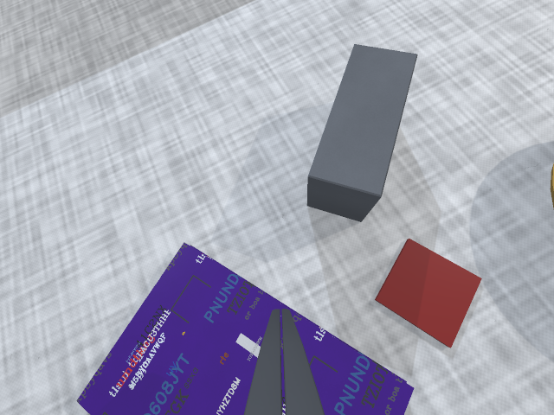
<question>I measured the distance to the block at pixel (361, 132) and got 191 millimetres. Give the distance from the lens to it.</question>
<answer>The depth is 191 millimetres.</answer>
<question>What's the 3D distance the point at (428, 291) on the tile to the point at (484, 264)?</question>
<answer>Straight line: 56 millimetres.</answer>
